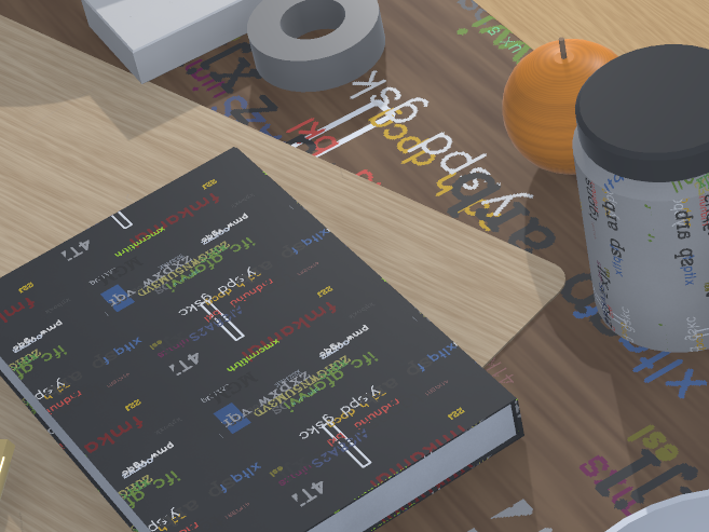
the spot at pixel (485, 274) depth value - 1049 millimeters
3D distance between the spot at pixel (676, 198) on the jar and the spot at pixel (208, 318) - 211 millimeters
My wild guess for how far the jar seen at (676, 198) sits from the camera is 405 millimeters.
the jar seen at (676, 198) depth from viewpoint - 933 millimeters
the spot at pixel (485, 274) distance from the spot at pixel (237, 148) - 135 millimeters
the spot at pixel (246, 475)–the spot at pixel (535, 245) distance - 182 millimeters
